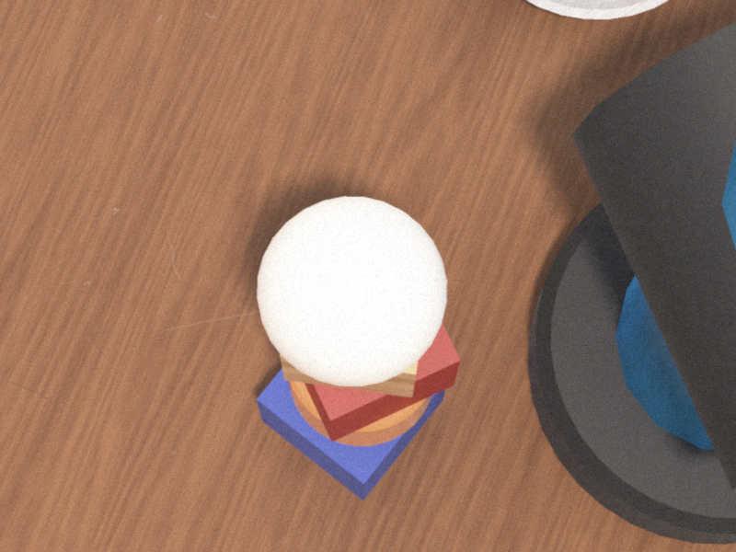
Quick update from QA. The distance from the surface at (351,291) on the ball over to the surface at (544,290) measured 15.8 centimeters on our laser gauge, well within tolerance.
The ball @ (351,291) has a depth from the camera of 45.9 centimeters.
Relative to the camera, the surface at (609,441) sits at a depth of 59.4 centimeters.
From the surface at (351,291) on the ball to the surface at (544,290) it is 15.8 centimeters.
